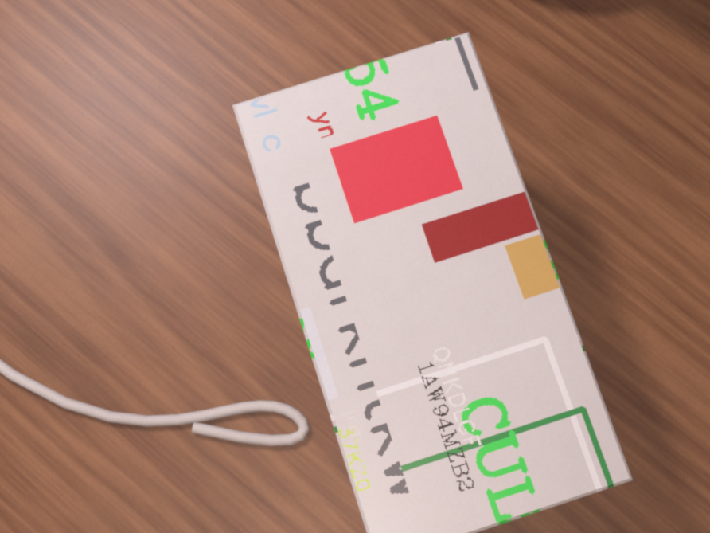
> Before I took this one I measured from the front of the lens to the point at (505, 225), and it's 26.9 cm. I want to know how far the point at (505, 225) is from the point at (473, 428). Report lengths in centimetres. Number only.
6.3
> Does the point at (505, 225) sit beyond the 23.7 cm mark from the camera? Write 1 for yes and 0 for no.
1
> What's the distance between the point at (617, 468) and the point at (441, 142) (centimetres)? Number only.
11.3
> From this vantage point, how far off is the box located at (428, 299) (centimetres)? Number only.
26.5
